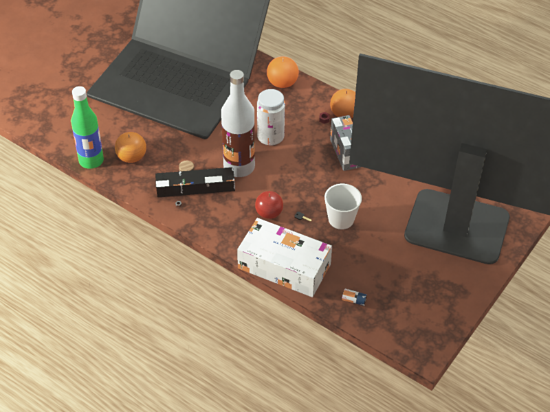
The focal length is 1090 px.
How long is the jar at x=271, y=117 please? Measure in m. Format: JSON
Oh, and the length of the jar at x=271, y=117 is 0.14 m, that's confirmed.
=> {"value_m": 0.14}
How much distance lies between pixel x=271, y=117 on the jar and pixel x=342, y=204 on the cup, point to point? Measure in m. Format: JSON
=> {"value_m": 0.27}
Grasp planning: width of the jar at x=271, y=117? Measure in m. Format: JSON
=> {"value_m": 0.06}
